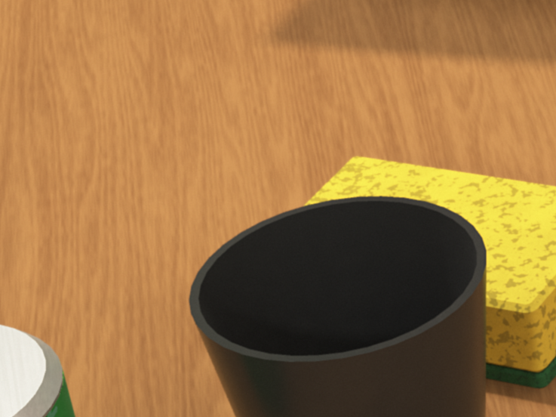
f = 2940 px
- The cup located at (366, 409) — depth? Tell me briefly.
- Roughly 864 millimetres from the viewpoint.
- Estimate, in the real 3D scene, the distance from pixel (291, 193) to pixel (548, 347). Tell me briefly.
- roughly 177 millimetres
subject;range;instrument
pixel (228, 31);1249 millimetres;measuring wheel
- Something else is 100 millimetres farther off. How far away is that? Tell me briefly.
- Going by the figure you gave, it's 1349 millimetres.
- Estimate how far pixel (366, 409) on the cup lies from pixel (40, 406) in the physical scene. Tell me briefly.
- I get 100 millimetres.
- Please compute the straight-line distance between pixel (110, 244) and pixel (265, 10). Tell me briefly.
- 186 millimetres
